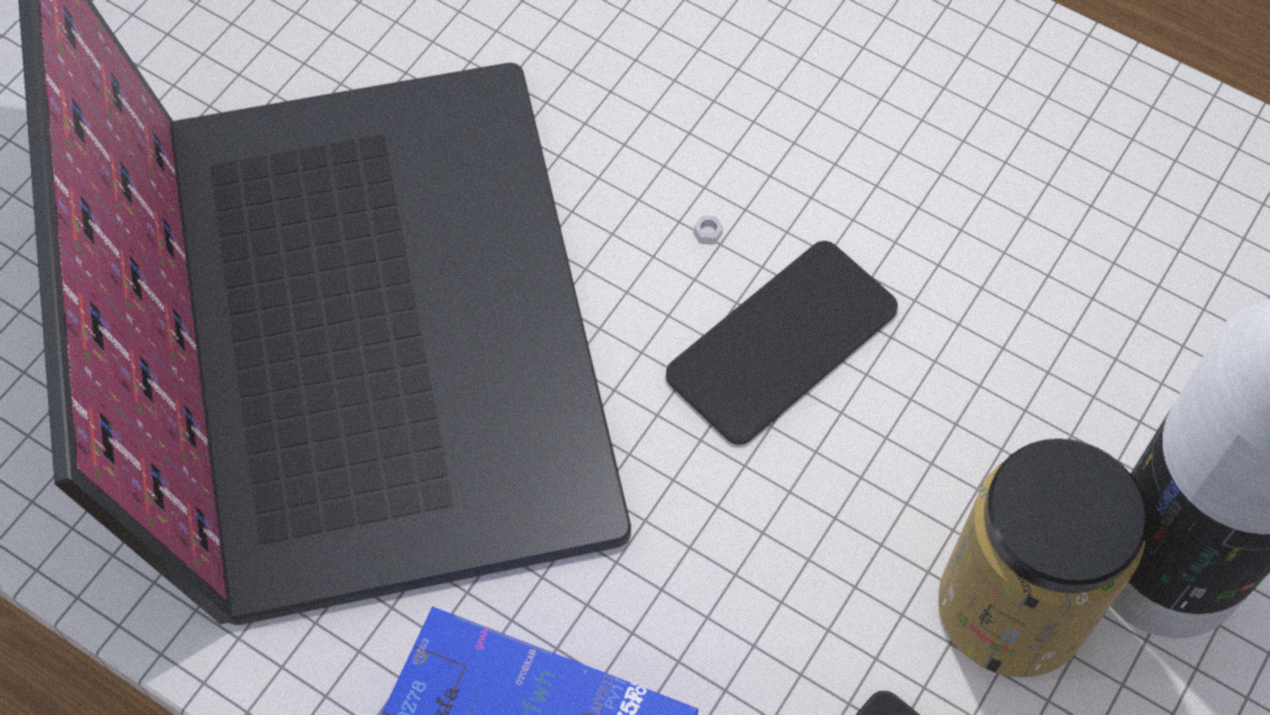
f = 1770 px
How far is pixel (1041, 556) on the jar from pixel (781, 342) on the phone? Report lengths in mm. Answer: 258 mm
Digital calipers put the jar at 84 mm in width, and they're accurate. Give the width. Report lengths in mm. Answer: 84 mm
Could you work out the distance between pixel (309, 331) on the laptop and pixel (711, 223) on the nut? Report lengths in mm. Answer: 265 mm
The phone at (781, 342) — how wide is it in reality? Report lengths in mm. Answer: 70 mm
